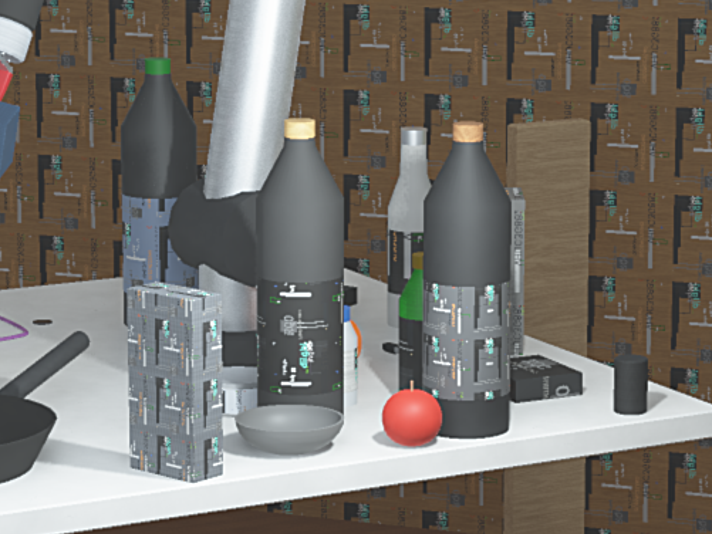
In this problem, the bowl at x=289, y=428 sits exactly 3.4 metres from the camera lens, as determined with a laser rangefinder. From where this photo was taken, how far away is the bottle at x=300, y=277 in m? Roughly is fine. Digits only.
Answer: 3.4
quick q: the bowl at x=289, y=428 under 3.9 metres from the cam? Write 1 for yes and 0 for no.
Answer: 1
